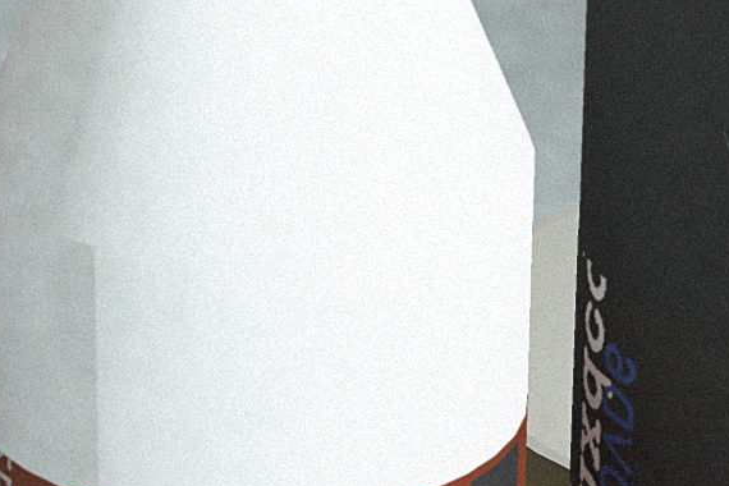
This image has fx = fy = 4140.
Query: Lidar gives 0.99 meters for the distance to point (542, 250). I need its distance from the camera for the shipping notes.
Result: 0.99 meters
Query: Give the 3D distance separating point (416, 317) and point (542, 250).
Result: 0.39 meters
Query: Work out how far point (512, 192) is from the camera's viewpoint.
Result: 0.62 meters
